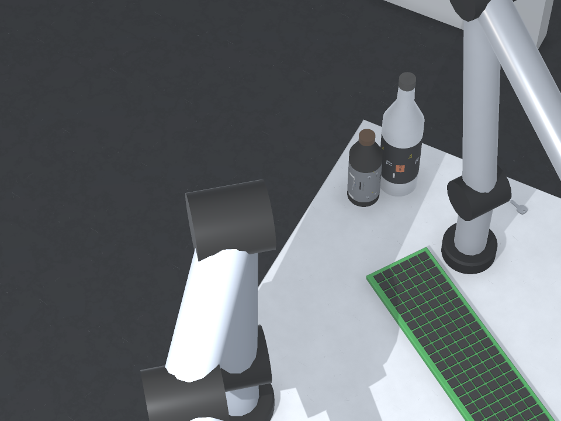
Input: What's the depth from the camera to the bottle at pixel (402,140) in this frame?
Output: 2.6 m
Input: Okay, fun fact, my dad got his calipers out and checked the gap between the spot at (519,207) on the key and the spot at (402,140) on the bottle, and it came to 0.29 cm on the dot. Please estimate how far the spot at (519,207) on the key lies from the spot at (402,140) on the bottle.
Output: It looks closer to 0.29 m, so I'd double-check that 0.29 cm.
